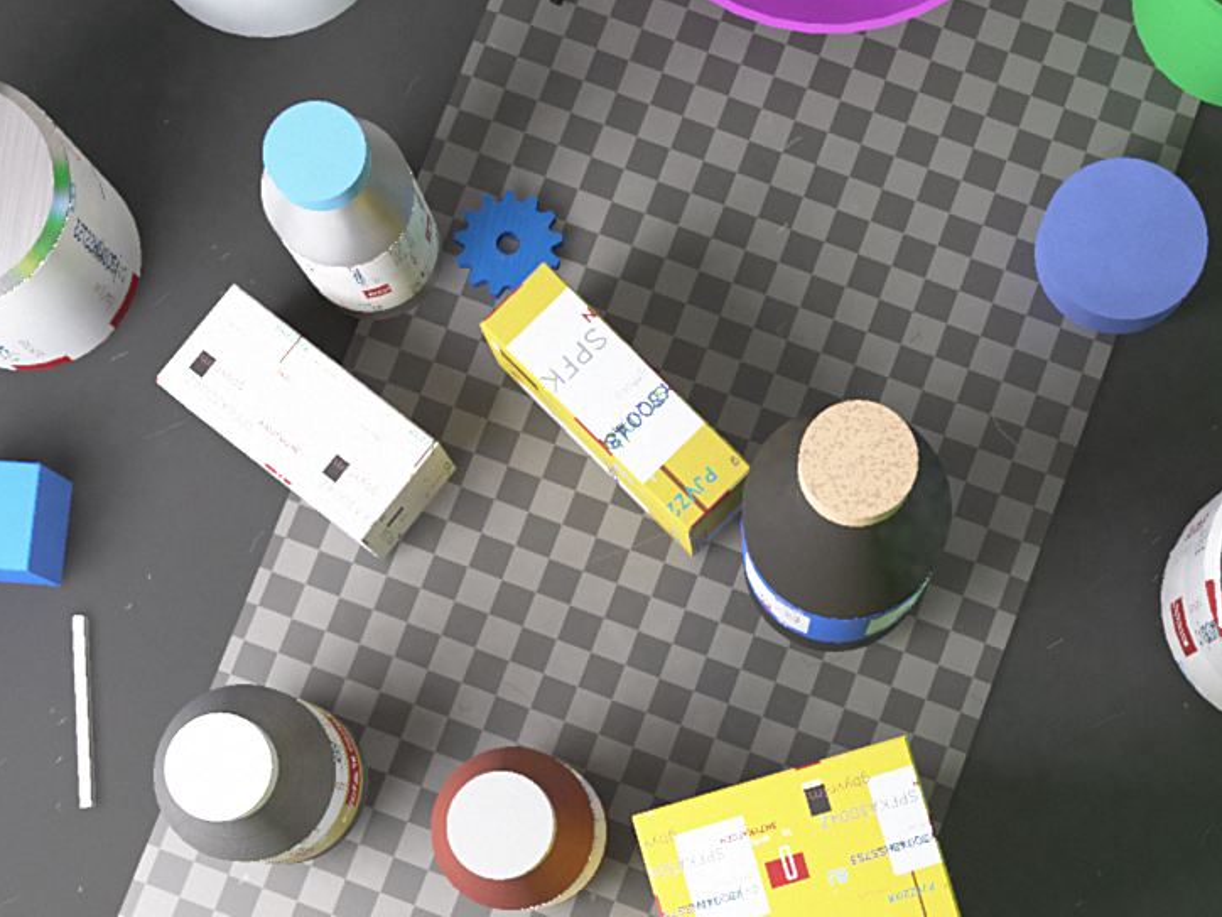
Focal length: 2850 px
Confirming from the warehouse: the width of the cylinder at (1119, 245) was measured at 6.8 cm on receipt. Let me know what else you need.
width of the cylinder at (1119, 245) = 6.8 cm
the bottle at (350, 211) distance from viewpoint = 106.1 cm
